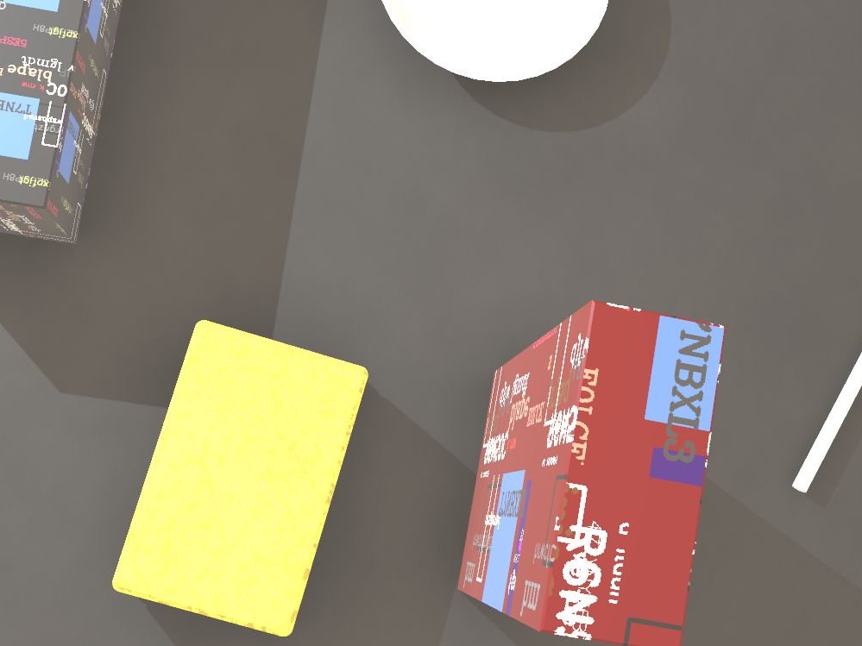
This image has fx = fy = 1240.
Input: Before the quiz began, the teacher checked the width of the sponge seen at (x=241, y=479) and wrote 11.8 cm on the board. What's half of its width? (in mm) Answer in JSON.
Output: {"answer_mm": 59}
